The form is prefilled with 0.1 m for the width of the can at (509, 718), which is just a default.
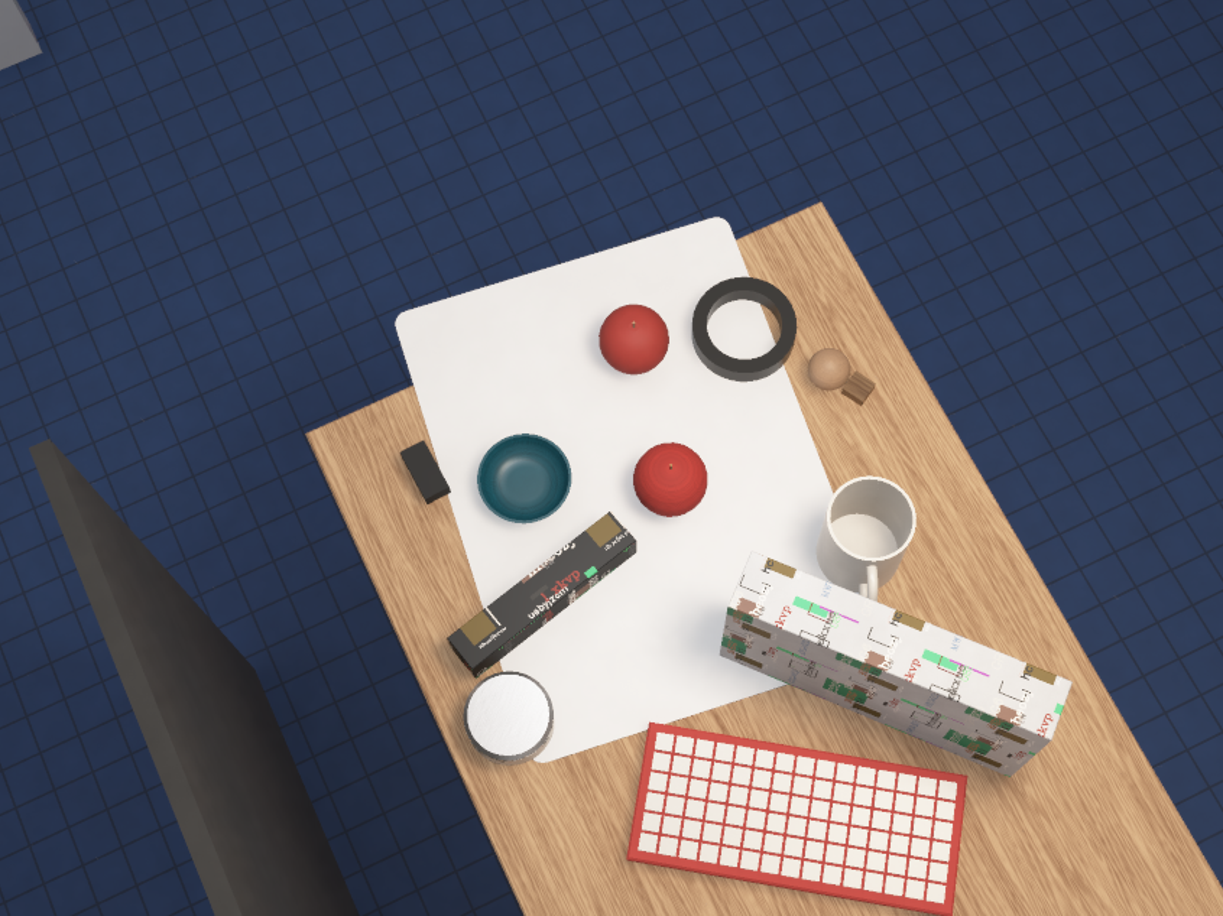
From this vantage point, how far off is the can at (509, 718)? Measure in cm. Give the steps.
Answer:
True size ≈ 8.4 cm
Edges: (464, 718), (554, 718)
Size in the image = 554 - 464 = 90 px
Focal length ≈ 1860 px
Depth = focal length * true size / size in the image = 1860 * 8.4 / 90 = 173.6 cm
